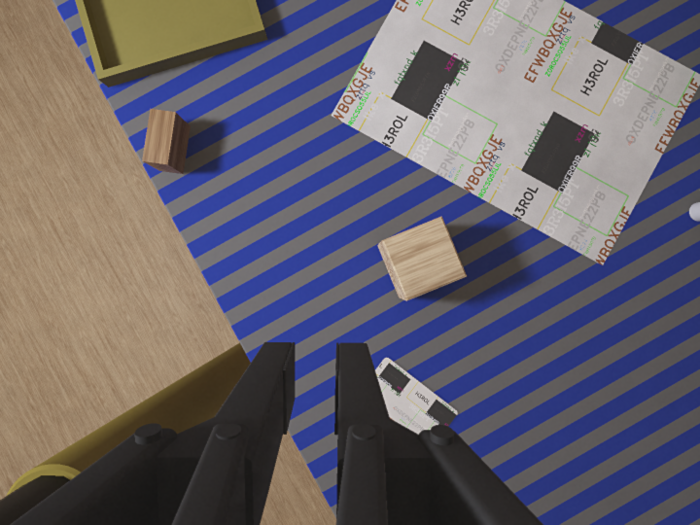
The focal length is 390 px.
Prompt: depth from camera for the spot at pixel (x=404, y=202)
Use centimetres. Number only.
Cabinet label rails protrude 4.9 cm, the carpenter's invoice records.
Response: 37.6

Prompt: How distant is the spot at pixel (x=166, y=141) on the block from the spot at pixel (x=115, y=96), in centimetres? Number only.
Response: 9.2

